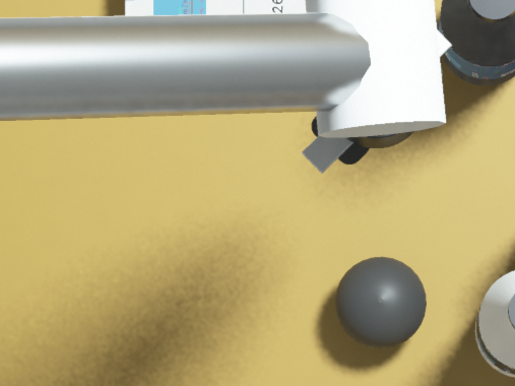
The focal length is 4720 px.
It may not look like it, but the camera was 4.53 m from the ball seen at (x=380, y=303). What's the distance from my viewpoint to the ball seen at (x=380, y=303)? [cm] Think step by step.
Distance = 453.0 cm (given)
No estimate is needed, so the answer is 453.0 cm.
